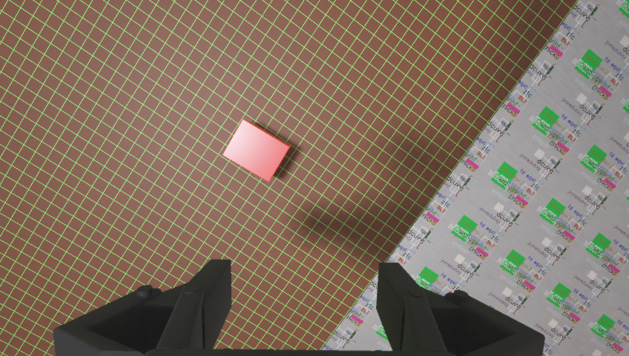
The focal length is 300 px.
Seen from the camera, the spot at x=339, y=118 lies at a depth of 27.2 cm.
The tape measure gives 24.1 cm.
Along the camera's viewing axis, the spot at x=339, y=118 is 24.1 cm out.
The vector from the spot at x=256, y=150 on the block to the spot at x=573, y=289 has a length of 112.3 cm.
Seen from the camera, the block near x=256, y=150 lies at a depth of 21.2 cm.
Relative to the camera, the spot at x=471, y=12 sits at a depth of 23.5 cm.
